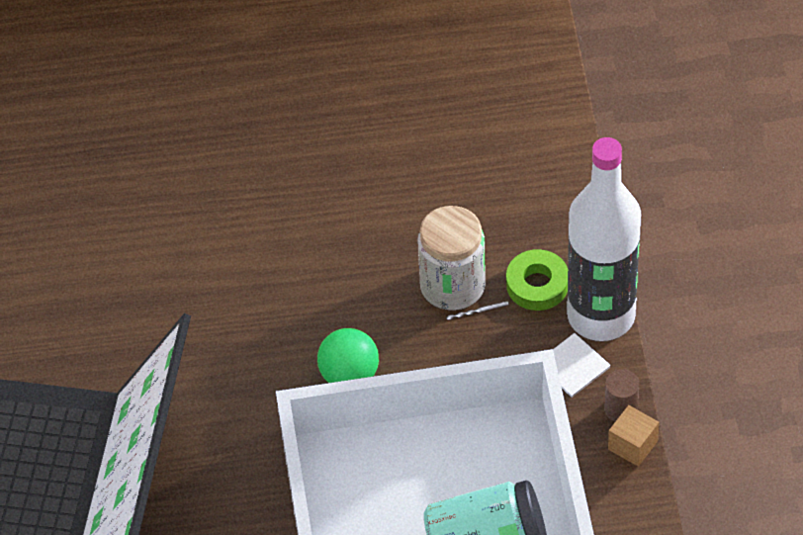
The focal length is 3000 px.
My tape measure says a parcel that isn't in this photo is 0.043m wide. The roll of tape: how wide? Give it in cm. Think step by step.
Depth ~ 334.2 cm
Endpoints: (506, 279), (567, 279)
Size in pixels = 567 - 506 = 61 px
Actual size = depth * size in pixels / focal length = 334.2 * 61 / 3000 = 6.8 cm
